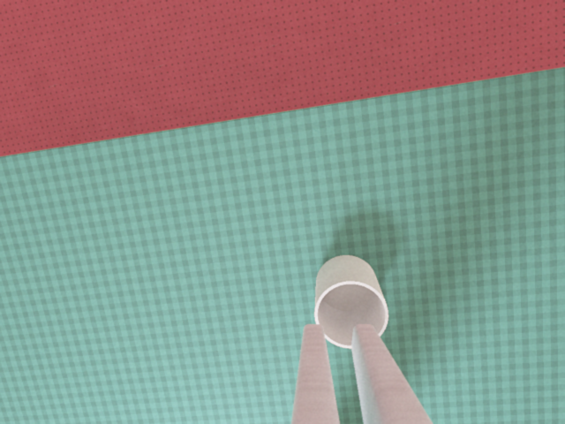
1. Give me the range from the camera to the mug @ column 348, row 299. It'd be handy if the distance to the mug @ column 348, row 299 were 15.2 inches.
20.1 inches
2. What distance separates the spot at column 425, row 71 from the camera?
45.9 inches
